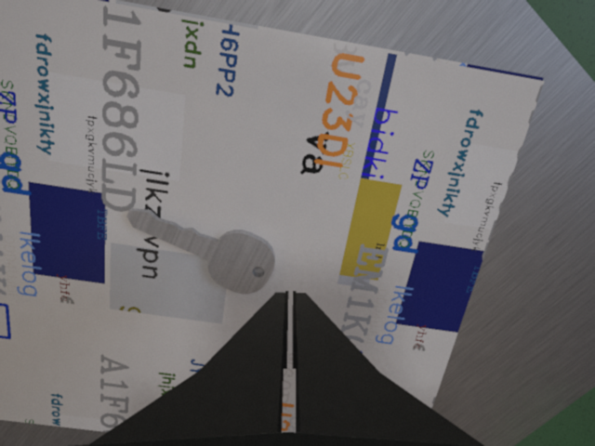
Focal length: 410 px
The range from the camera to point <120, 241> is 135 mm.
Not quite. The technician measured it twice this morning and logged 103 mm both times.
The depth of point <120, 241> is 103 mm.
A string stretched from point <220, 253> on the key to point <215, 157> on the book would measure 24 mm.
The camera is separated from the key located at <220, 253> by 102 mm.
